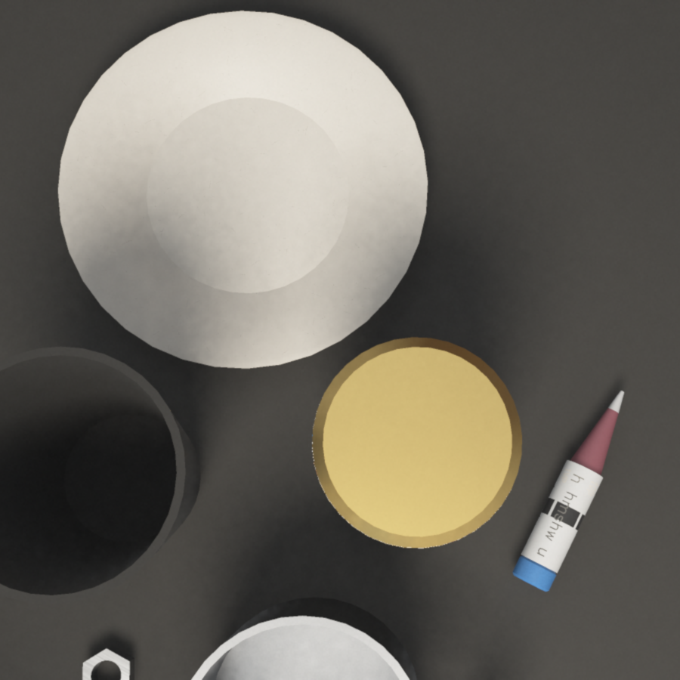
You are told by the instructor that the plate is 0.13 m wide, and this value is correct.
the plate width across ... 0.13 m
